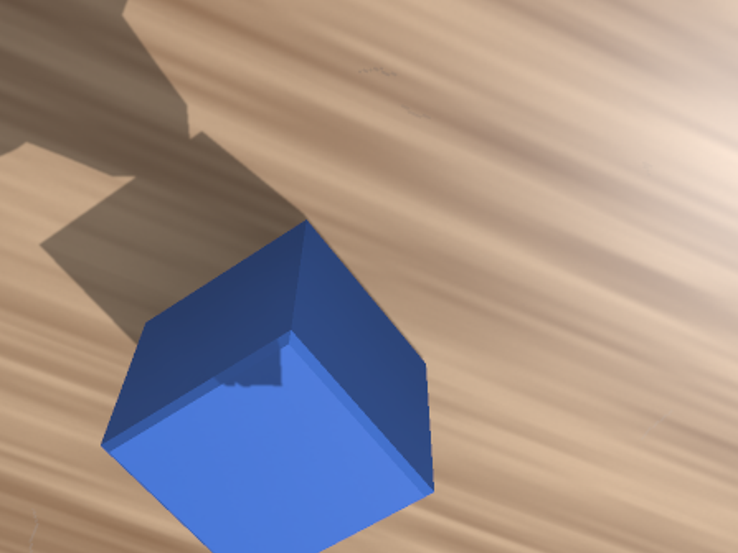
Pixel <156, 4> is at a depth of 14.1 centimetres.
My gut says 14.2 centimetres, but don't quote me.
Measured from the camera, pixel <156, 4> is 14.1 centimetres away.
